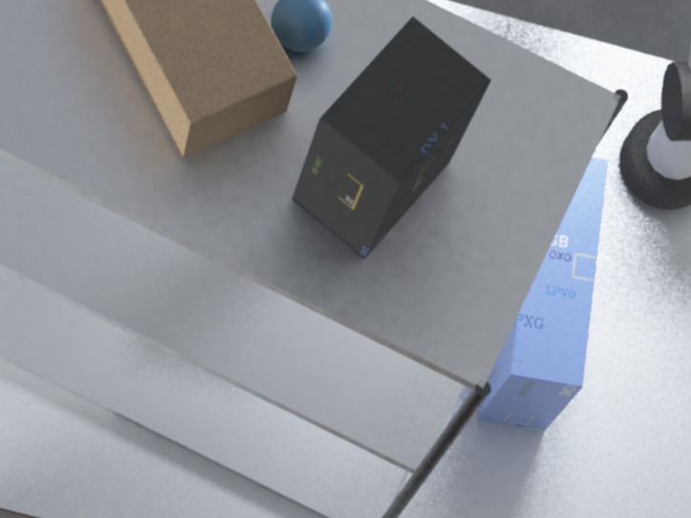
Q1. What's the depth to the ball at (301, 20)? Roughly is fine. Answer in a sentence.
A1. The camera is separated from the ball at (301, 20) by 1.7m.

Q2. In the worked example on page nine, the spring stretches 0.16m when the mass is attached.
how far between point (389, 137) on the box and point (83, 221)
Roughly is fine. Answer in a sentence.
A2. Going straight from point (389, 137) on the box to point (83, 221) covers 0.5m.

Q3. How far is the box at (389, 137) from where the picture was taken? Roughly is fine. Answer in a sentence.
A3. In camera coordinates, the box at (389, 137) has a depth of 1.6m.

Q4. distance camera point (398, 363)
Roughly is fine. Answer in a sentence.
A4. In camera coordinates, point (398, 363) has a depth of 2m.

